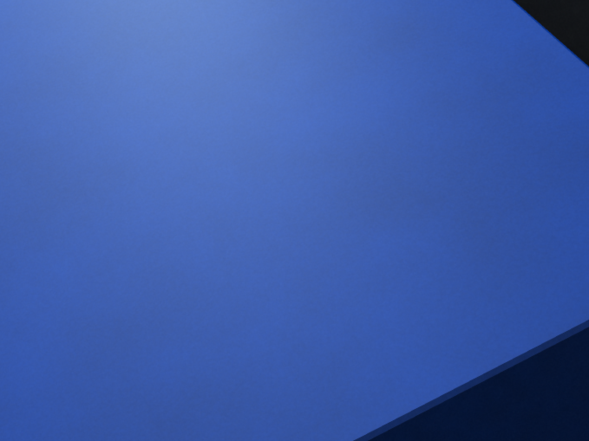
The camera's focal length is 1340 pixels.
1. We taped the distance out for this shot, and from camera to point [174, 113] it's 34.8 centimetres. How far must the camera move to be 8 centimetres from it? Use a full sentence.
Going by the figure you gave, it's 26.8 centimetres.
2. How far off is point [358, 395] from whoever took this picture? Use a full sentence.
Point [358, 395] is at a depth of 27.1 centimetres.
